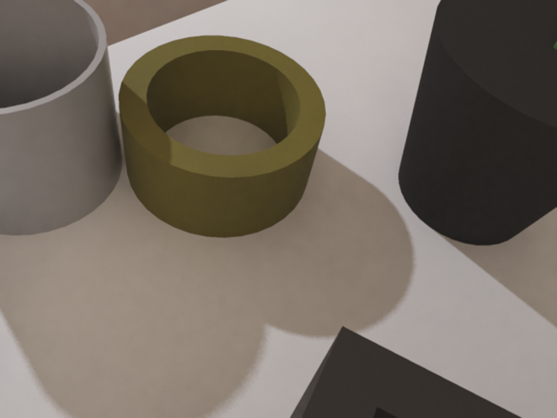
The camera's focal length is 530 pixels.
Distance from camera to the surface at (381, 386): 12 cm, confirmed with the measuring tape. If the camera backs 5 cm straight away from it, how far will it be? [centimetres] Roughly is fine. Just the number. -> 17
